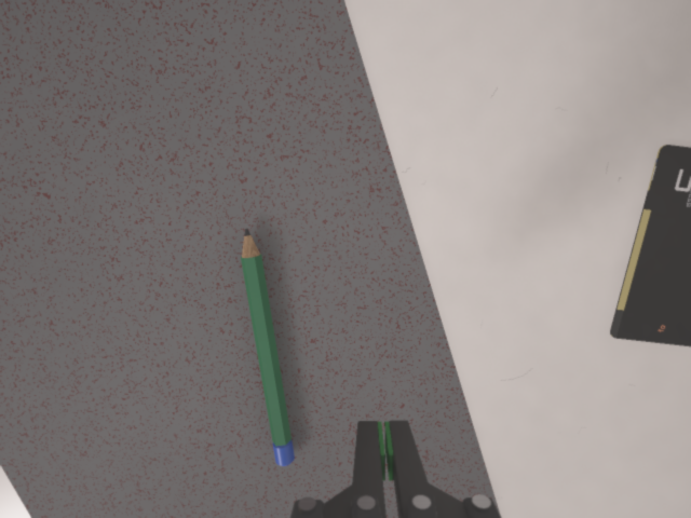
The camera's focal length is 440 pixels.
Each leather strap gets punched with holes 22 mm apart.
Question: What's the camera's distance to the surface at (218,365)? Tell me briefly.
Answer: Roughly 203 mm.

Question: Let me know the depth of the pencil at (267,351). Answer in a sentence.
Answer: The depth is 192 mm.

